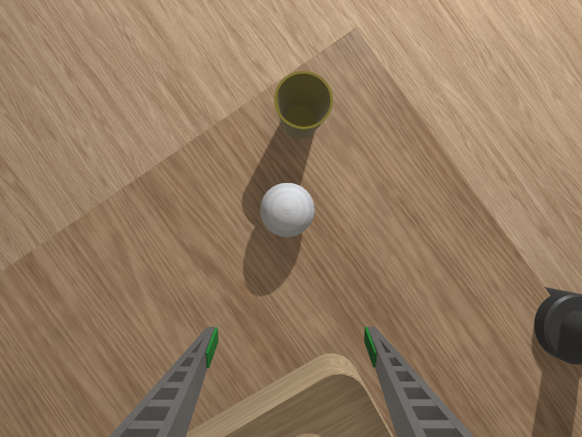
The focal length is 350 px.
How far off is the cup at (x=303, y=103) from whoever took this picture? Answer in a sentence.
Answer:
Relative to the camera, the cup at (x=303, y=103) sits at a depth of 0.456 m.
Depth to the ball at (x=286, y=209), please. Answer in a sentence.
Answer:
The z-distance from the camera to the ball at (x=286, y=209) is 0.394 m.
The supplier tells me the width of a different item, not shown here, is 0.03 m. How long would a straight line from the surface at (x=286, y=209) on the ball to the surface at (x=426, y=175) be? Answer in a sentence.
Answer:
Measured in 3D, the distance from the surface at (x=286, y=209) on the ball to the surface at (x=426, y=175) is 0.208 m.
